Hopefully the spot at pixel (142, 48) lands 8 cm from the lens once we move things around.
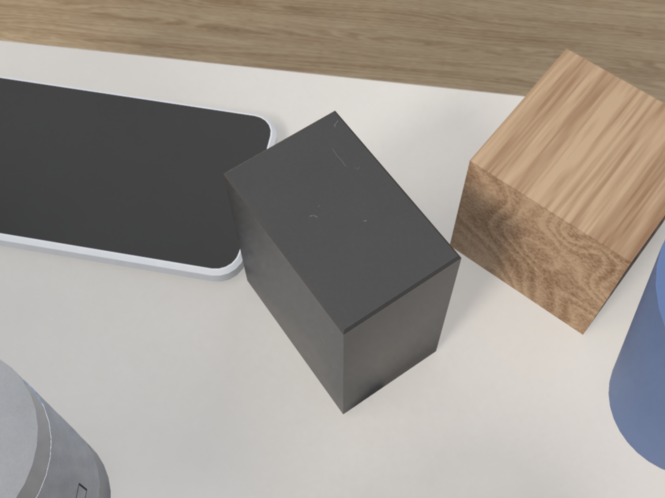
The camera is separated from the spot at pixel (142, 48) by 121 cm.
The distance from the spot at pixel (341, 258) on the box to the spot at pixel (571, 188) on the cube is 8 cm.
